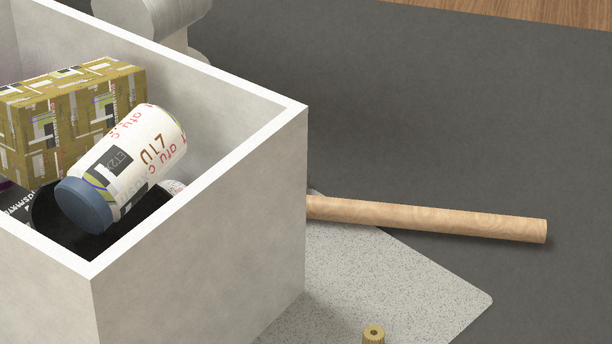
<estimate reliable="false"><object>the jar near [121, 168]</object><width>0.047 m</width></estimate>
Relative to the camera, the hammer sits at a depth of 1.034 m.
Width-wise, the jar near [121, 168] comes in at 0.059 m.
